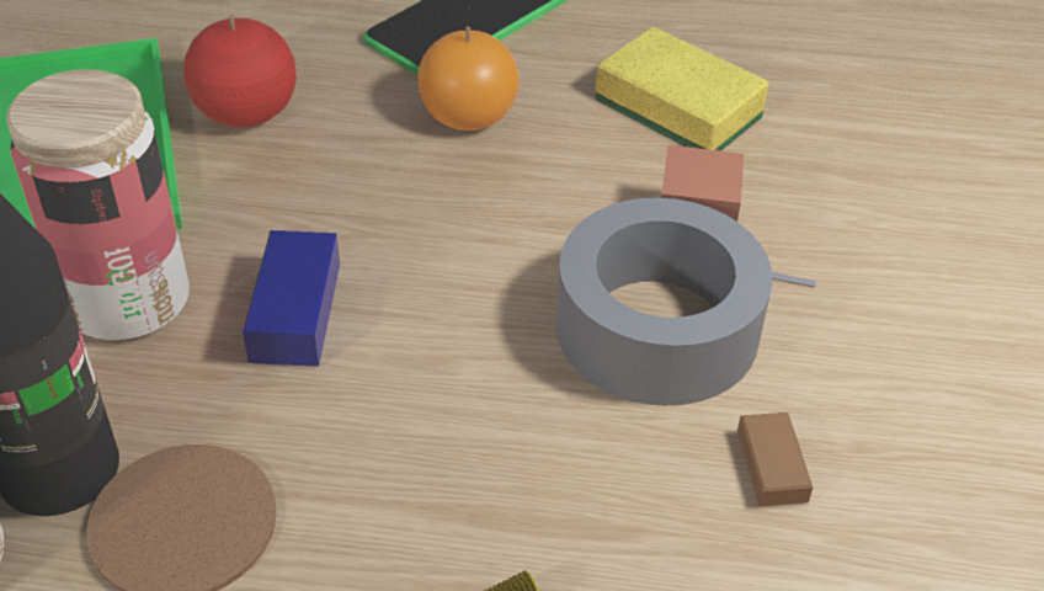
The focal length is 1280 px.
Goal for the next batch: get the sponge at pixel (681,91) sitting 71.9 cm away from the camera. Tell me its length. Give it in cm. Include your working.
Depth ≈ 85.8 cm
Edges: (608, 57), (751, 125)
Size in pixels = sqrt((751 - 608)^2 + (125 - 57)^2) = 158 px
Real size = depth * size in pixels / focal length = 85.8 * 158 / 1280 = 10.6 cm
